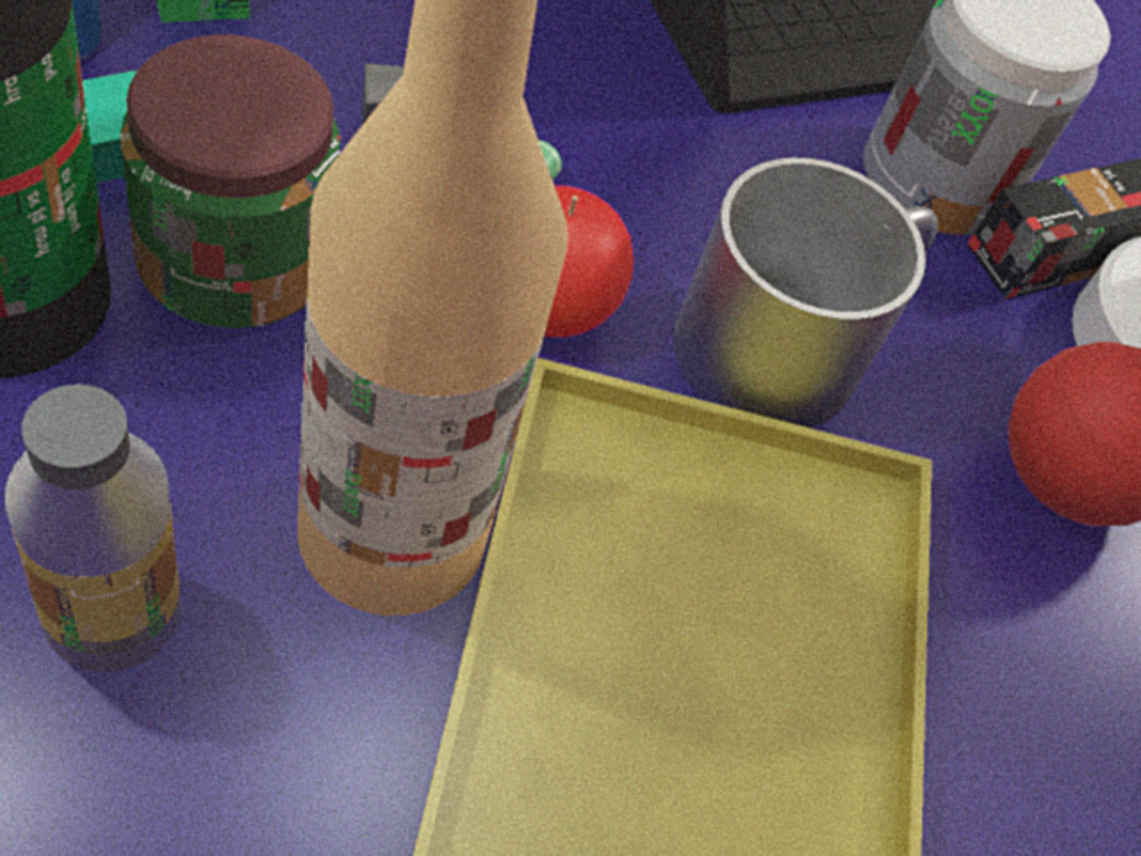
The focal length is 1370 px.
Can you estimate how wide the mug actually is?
86 millimetres
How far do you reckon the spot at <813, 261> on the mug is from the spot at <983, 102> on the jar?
107 millimetres
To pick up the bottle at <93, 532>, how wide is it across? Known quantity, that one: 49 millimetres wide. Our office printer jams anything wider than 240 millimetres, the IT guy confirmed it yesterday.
49 millimetres
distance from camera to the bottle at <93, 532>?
429 millimetres
